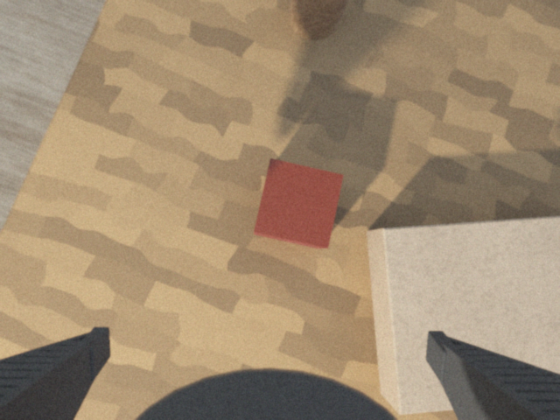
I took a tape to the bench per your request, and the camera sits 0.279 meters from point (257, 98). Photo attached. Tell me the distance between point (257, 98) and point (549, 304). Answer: 0.197 meters
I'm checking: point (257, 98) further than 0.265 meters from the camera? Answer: Yes
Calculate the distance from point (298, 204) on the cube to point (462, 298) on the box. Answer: 0.097 meters
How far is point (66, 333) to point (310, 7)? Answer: 0.226 meters
